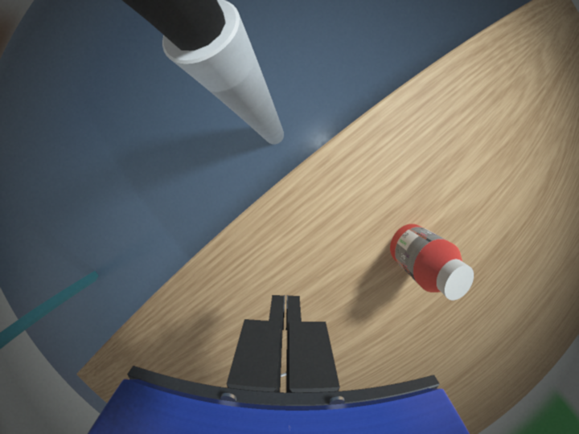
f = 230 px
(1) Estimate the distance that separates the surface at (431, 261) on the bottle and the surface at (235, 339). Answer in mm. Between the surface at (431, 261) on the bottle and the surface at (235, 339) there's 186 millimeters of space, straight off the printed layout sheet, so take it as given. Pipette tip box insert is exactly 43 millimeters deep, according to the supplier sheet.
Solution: 186 millimeters
